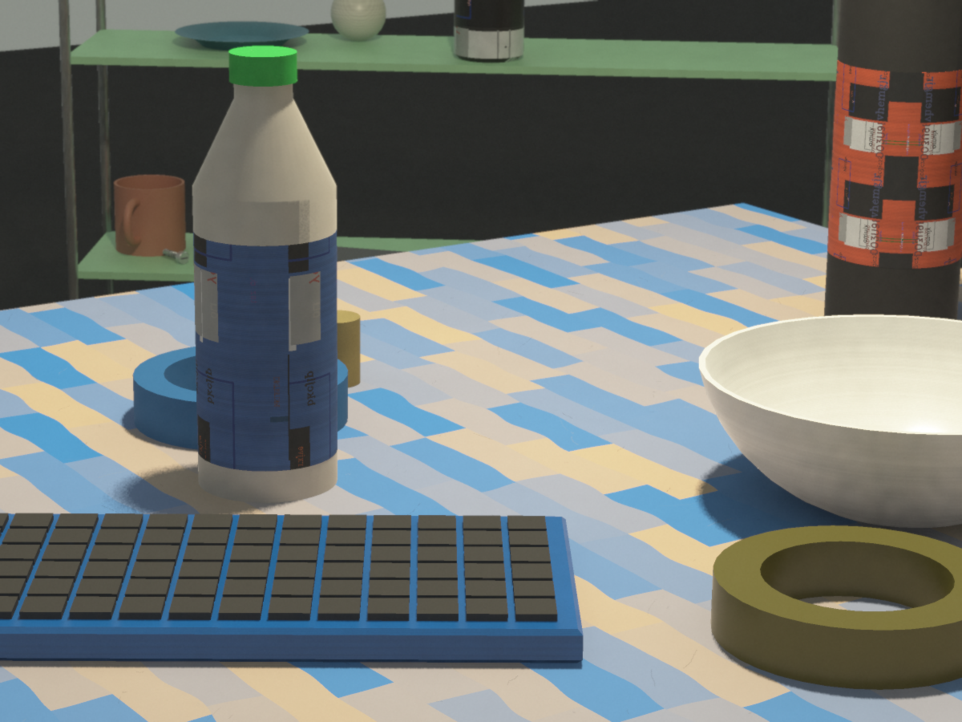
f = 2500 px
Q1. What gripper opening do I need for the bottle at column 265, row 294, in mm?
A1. 63 millimetres

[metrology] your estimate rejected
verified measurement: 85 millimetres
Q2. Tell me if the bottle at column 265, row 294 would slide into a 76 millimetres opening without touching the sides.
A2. no

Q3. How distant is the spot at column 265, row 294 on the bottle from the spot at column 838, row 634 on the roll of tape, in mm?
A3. 420 millimetres

